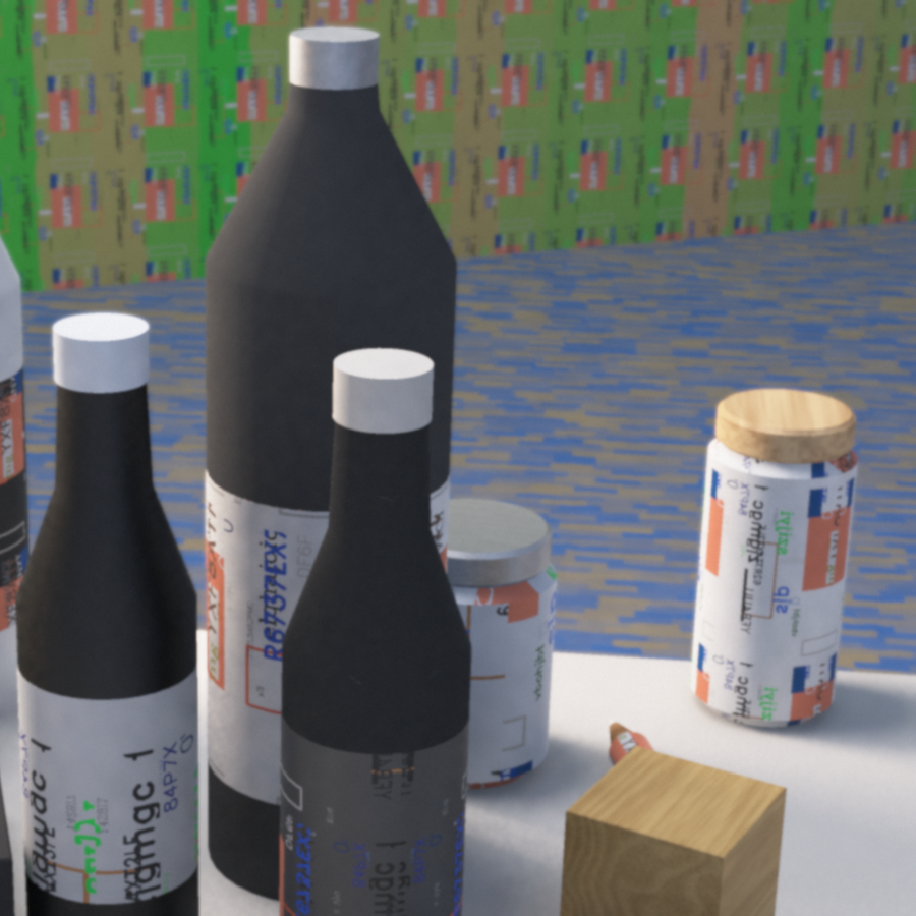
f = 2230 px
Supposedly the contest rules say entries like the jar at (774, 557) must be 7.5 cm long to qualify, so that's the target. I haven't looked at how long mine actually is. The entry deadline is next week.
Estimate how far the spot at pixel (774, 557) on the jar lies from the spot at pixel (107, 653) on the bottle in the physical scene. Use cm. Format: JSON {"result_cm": 33.6}
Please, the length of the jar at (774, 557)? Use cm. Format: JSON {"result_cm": 14.3}
